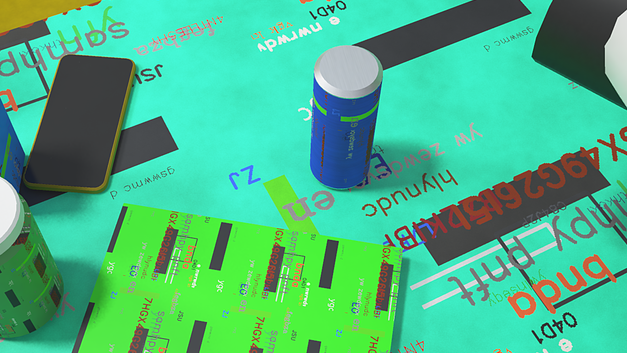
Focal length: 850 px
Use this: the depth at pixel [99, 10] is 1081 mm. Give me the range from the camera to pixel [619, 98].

Approx. 648 mm.

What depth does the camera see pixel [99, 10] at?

1081 mm.

